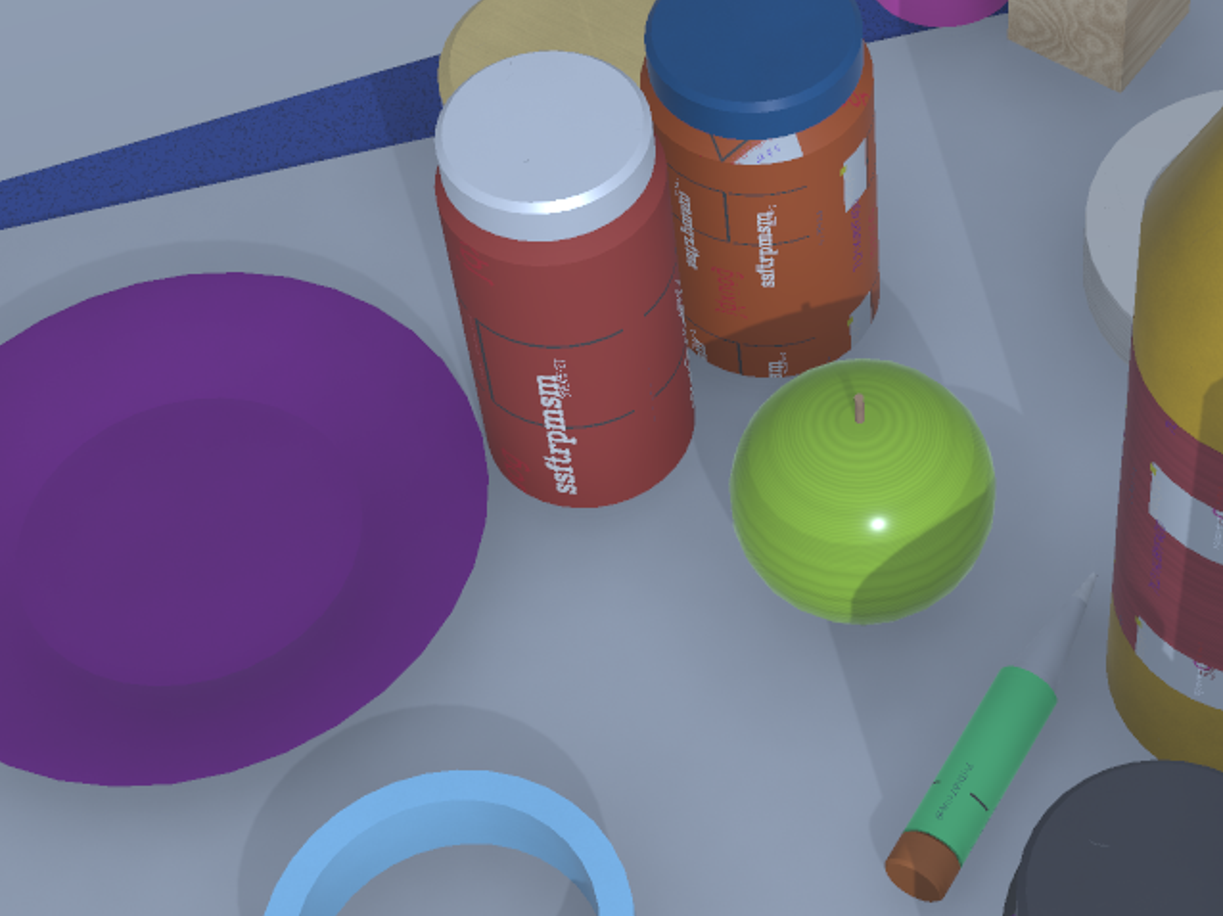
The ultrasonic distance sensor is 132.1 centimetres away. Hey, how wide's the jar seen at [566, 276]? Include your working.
Depth: about 77.0 cm
Endpoints: (458, 301), (676, 257)
Size in the image = sqrt((676 - 458)^2 + (301 - 257)^2) = 222 px
Focal length: about 2920 px
Real size = depth * size in the image / focal length = 77.0 * 222 / 2920 = 5.9 cm
